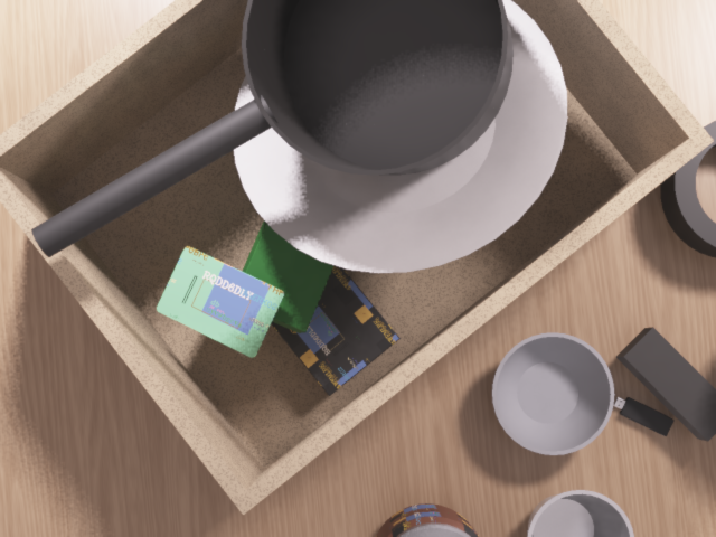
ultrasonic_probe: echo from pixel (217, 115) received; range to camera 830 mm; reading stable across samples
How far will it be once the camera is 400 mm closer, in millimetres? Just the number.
430

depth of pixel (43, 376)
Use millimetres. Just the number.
820

